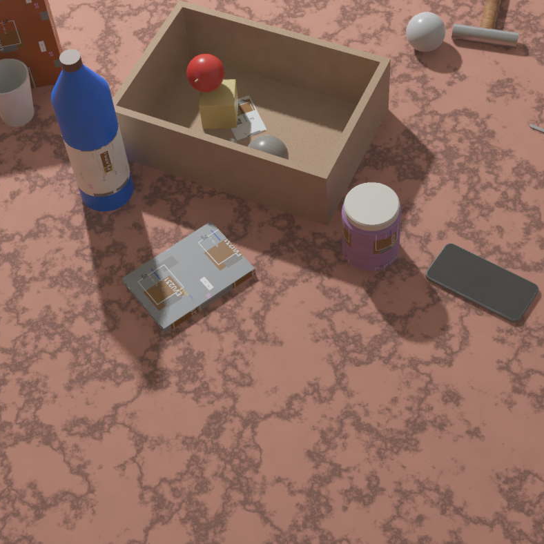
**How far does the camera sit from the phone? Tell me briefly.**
Estimated at 1.74 m.

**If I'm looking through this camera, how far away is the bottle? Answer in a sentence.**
The depth is 1.73 m.

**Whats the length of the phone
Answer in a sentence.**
I'd say 0.16 m.

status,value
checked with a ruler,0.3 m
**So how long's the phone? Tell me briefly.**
0.3 m.

